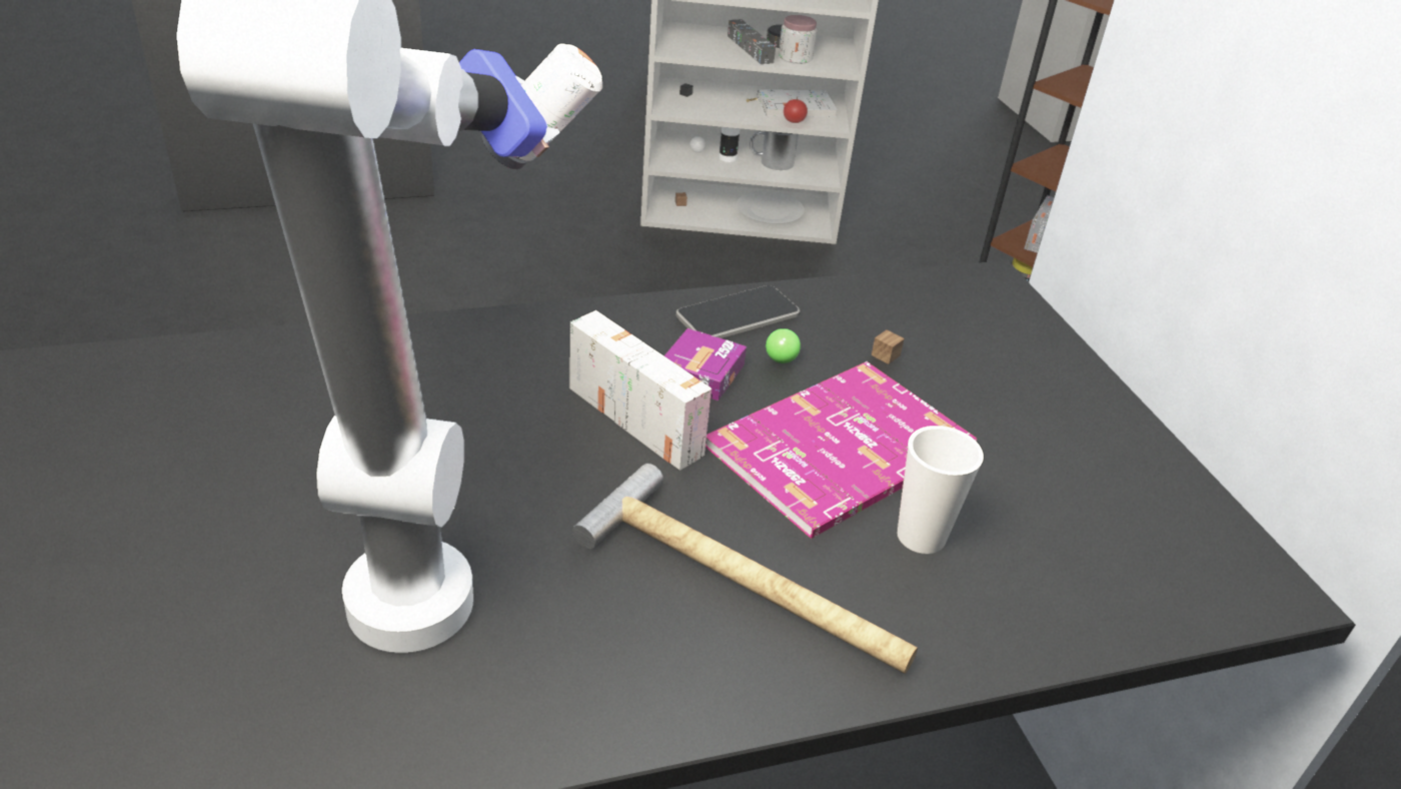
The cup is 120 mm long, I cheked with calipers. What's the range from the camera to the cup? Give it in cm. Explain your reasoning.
Actual span = 12.0 cm (as stated)
Edges: (904, 544), (954, 429)
Apparent span = sqrt((954 - 904)^2 + (544 - 429)^2) = 125 px
Focal length ≈ 1100 px
Distance = focal length * actual span / apparent span = 1100 * 12.0 / 125 = 105.6 cm
